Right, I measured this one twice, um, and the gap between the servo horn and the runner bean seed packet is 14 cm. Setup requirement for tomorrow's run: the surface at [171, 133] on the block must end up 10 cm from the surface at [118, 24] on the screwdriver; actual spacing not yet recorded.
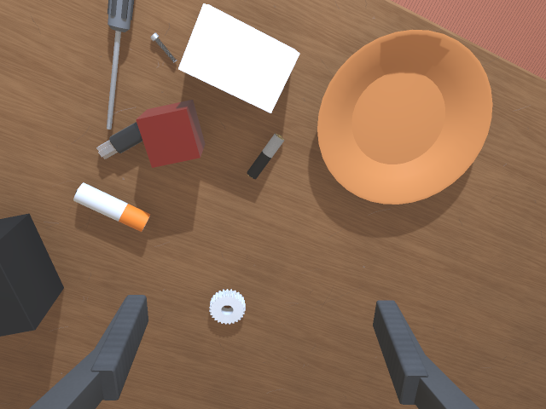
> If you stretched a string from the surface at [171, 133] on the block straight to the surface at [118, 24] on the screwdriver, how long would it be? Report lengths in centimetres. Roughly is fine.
9
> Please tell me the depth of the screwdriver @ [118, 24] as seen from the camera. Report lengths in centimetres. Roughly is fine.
32
